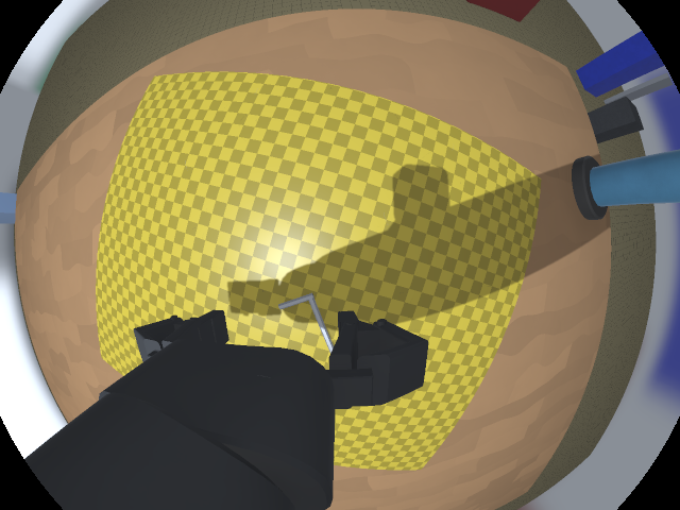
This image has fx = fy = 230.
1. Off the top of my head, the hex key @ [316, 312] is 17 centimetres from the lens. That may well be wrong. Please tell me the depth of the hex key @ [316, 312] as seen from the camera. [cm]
About 19 centimetres.
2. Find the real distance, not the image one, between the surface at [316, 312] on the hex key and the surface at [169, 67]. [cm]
About 34 centimetres.
